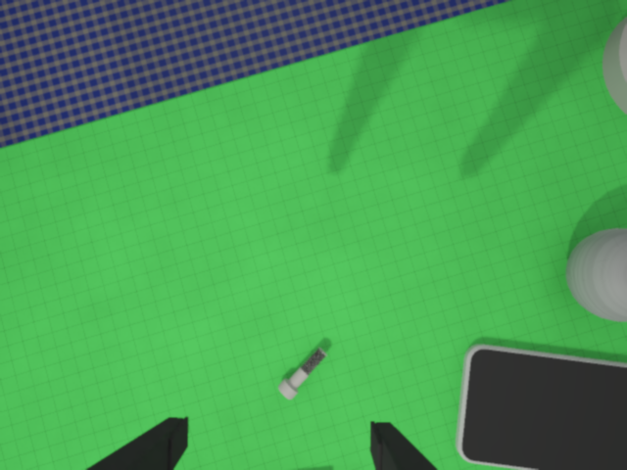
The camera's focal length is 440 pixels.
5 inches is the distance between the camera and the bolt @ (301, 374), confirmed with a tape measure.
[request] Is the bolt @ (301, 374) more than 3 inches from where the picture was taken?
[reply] yes
